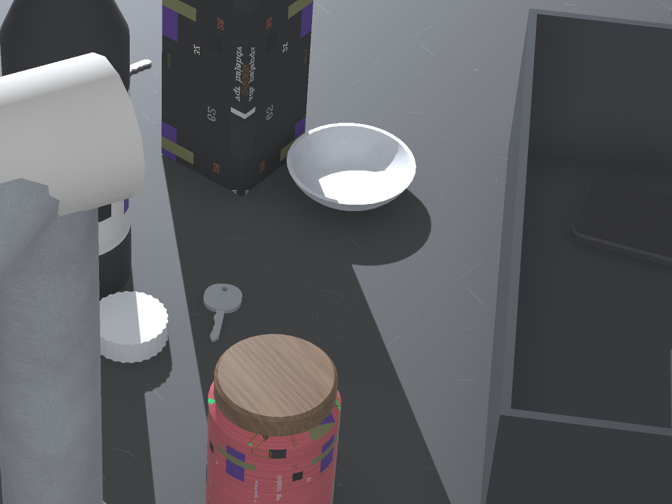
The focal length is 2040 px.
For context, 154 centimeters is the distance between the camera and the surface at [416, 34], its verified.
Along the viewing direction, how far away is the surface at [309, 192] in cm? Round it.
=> 136 centimeters
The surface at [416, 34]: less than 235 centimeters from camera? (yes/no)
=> yes
